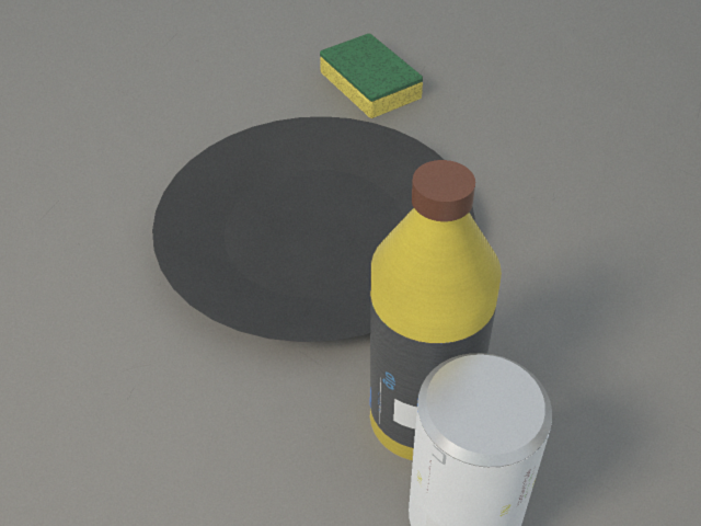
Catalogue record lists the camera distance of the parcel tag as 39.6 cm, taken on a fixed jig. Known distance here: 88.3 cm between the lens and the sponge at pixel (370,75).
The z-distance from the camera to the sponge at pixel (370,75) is 88.3 cm.
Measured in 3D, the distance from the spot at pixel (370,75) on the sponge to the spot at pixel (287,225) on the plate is 21.6 cm.
